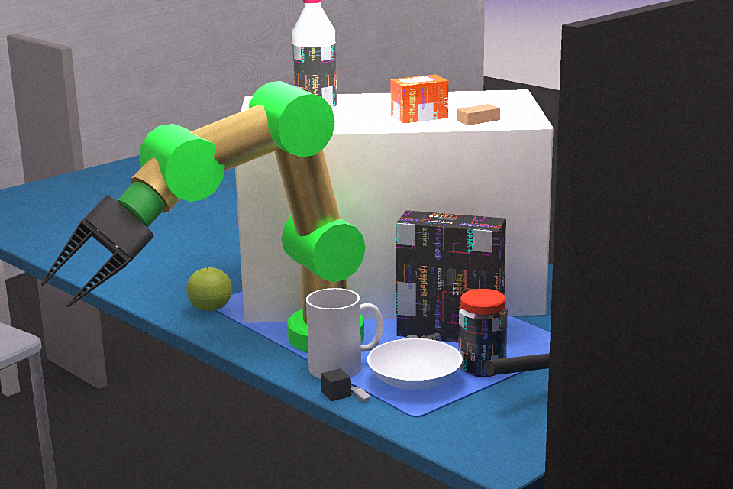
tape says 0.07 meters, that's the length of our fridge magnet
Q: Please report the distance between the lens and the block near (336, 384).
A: Looks like 1.7 meters.
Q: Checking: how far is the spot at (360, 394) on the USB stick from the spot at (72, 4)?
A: Just about 3.2 meters.
